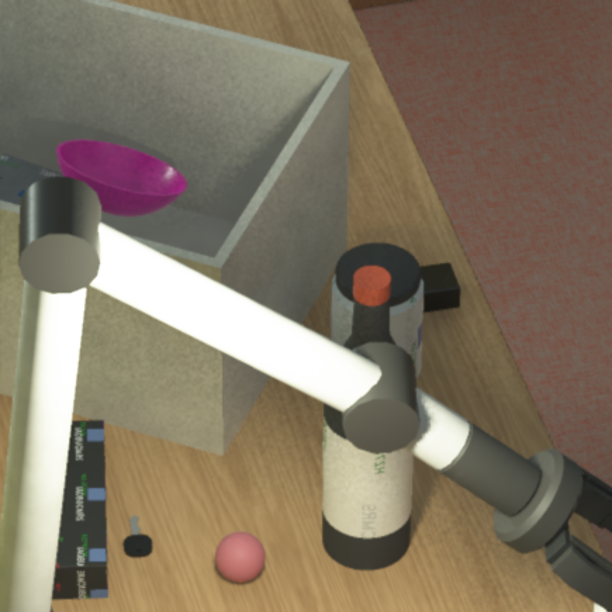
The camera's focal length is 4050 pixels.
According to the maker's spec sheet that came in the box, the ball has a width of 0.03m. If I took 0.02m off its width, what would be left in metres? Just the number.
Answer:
0.01
